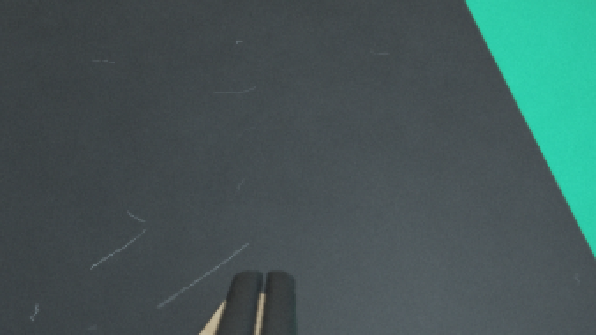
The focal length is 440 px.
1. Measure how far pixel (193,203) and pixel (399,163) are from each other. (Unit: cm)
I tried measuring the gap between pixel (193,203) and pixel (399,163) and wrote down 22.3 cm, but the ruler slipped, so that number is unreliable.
My estimate is 11.2 cm.
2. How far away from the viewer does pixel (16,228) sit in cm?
Pixel (16,228) sits about 21.1 cm away.
